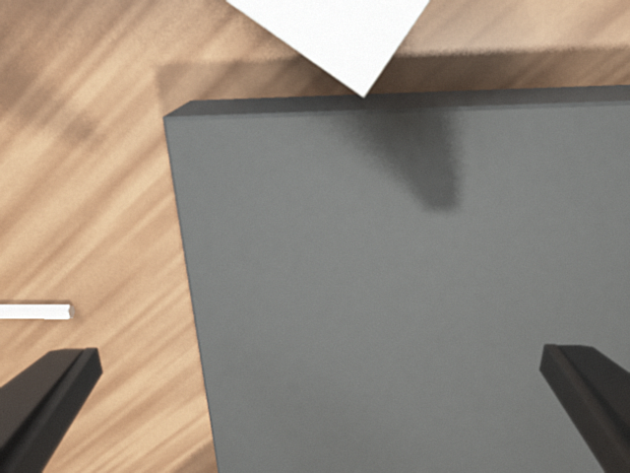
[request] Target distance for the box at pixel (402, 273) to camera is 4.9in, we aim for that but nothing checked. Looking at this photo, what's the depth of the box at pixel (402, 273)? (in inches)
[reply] 4.7in.
